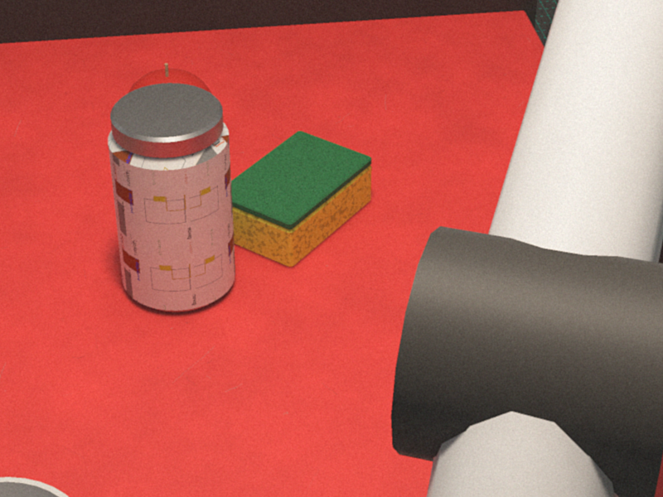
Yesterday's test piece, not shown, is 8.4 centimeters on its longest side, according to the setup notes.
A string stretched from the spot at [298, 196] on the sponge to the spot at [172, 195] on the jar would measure 12.6 centimeters.
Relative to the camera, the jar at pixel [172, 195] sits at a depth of 87.7 centimeters.
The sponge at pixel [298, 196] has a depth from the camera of 97.8 centimeters.
